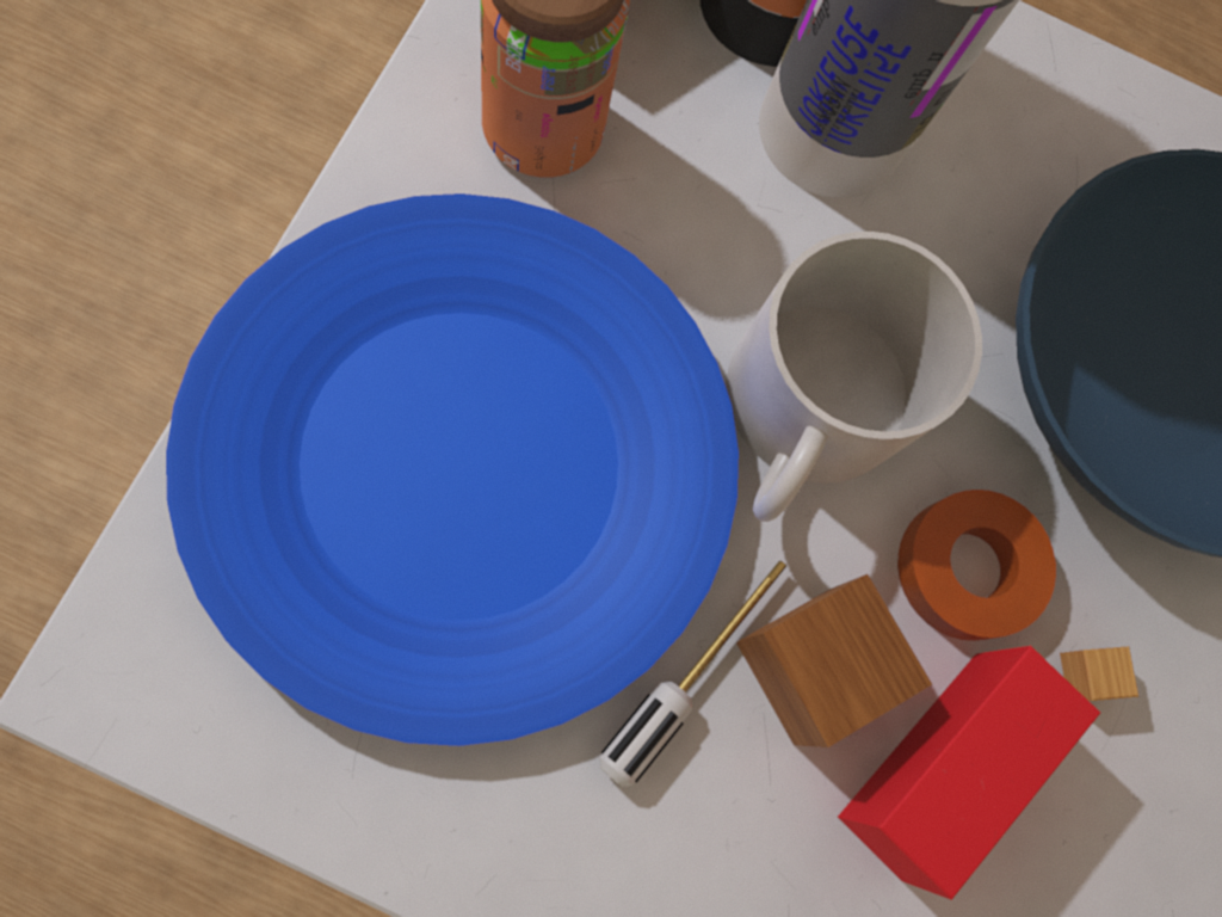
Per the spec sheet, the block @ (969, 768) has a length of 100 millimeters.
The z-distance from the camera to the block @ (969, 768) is 407 millimeters.
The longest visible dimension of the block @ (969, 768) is 100 millimeters.
